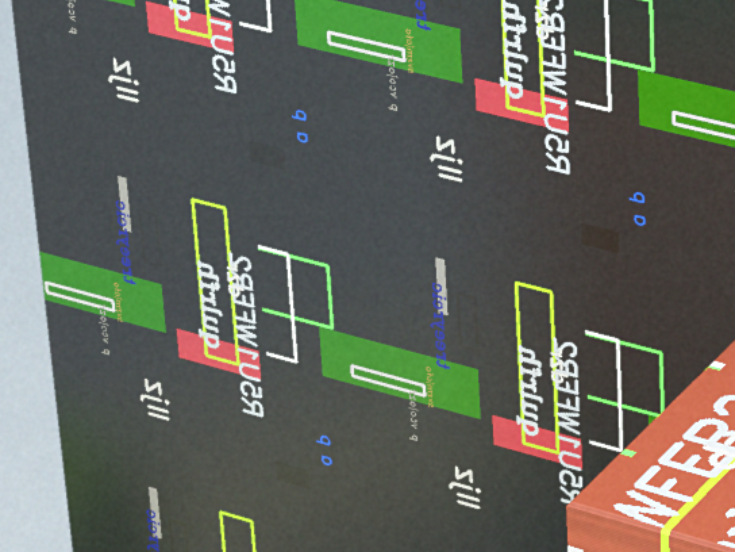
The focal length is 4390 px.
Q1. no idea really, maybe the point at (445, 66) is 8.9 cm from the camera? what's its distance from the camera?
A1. about 84.6 cm

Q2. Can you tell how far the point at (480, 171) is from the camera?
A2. about 85.3 cm

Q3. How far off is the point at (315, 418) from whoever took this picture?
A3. about 90.9 cm

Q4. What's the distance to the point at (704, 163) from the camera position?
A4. about 82.3 cm

